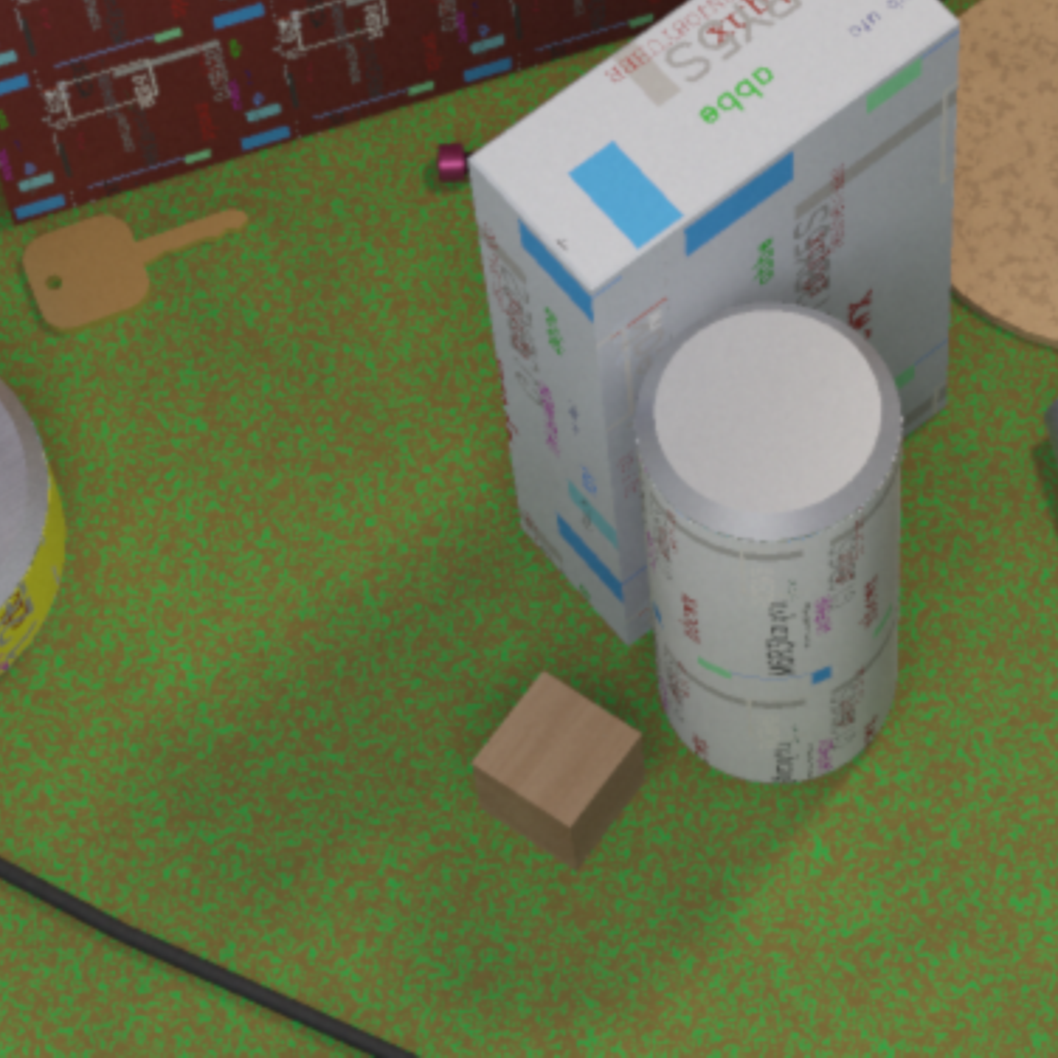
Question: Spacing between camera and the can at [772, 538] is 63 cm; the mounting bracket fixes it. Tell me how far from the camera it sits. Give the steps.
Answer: Distance from the camera ≈ 63.0 cm (from the question)
Answer: 63.0 cm
